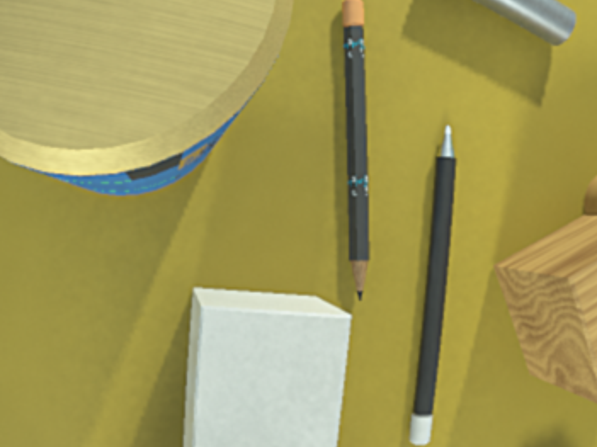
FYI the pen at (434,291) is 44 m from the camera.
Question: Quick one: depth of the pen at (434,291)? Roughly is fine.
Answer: Roughly 0.22 m. The 44 m figure must have the wrong number or unit.

